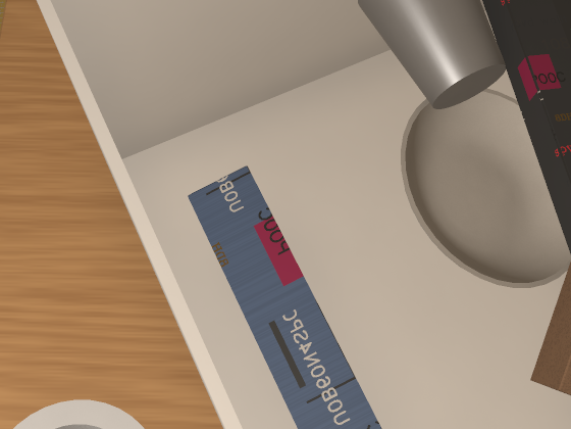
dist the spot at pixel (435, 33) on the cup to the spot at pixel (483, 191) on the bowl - 0.107 meters
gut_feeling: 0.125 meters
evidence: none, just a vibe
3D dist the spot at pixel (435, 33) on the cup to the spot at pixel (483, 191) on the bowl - 0.107 meters
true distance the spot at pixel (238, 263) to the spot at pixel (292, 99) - 0.189 meters
